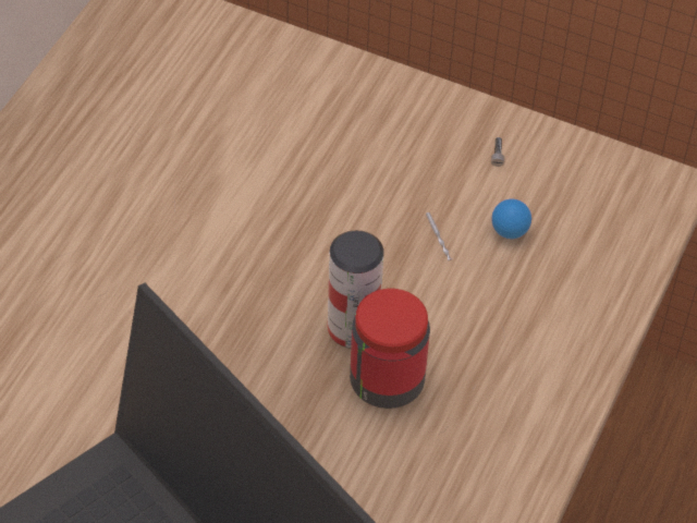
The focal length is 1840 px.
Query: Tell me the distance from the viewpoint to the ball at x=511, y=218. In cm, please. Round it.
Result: 194 cm.
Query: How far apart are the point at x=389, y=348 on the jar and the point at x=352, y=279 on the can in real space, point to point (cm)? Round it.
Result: 8 cm.
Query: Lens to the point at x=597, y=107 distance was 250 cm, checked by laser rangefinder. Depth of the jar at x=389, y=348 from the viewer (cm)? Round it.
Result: 175 cm.
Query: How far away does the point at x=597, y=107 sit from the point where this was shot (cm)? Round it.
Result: 250 cm.
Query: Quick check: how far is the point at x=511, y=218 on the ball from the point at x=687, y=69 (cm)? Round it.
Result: 55 cm.
